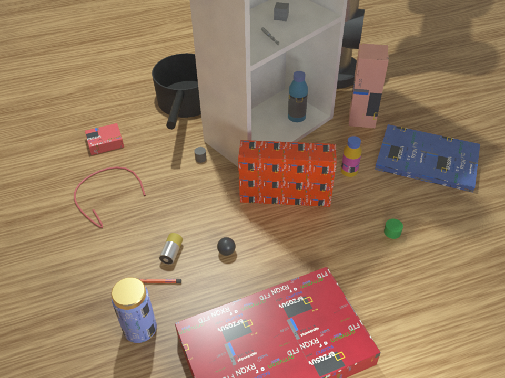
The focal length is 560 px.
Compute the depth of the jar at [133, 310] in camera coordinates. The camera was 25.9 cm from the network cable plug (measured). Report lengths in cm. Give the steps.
True size ≈ 6.3 cm
Edge pixels: (116, 315), (151, 304)
Size in pixels = √((151 − 116)² + (315 − 304)²) = 37 px
Depth = focal length × true size ÷ size in pixels = 560 × 6.3 ÷ 37 = 95.4 cm
